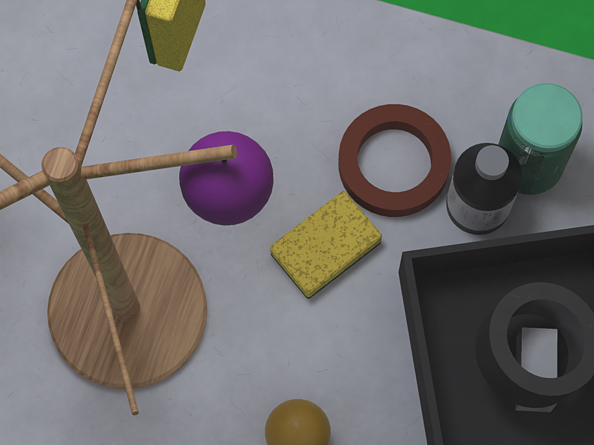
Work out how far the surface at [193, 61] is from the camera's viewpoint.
165.8 cm
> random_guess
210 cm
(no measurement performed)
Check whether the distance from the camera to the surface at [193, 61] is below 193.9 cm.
yes
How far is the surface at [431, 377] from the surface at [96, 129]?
43.9 cm
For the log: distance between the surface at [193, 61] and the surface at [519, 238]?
39.5 cm
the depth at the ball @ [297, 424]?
148.1 cm
